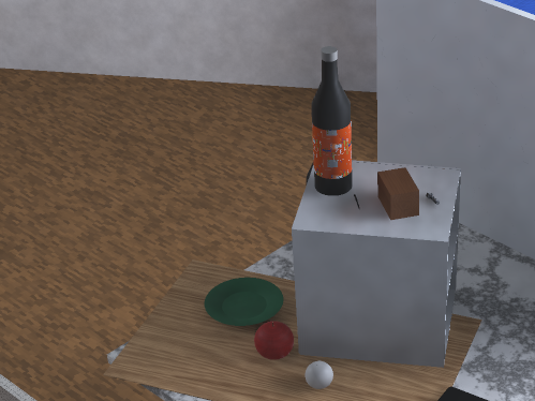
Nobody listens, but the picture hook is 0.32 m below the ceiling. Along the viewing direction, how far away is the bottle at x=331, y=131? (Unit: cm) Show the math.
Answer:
True span ≈ 7.2 cm
Edges: (312, 121), (350, 120)
Apparent span = √((350 - 312)² + (121 - 120)²) = 38 px
Focal length ≈ 1260 px
Depth = focal length · true span / apparent span = 1260 · 7.2 / 38 = 238.7 cm
